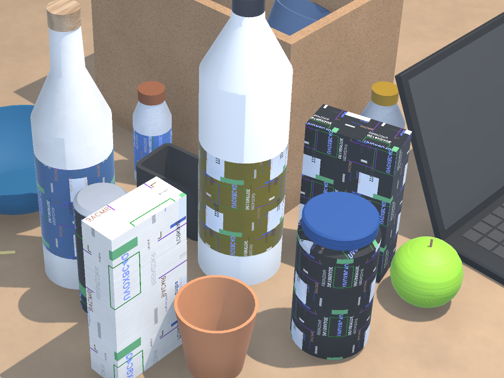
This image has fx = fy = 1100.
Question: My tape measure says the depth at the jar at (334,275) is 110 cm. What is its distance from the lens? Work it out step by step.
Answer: Depth: about 110.0 cm, as given
There's nothing to calculate: the depth is 110.0 cm.
